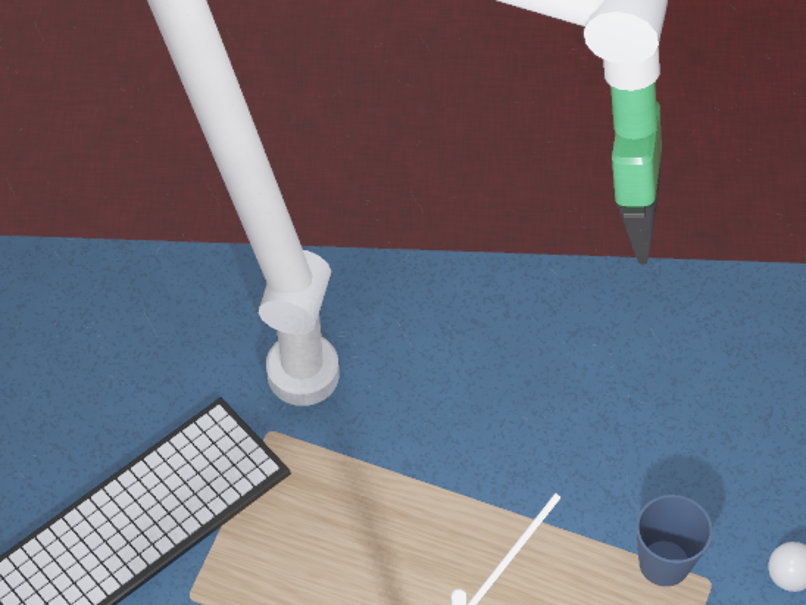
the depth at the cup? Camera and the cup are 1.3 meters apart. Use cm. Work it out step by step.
Depth ≈ 130.0 cm (your figure)
No estimate is needed, so the answer is 130.0 cm.
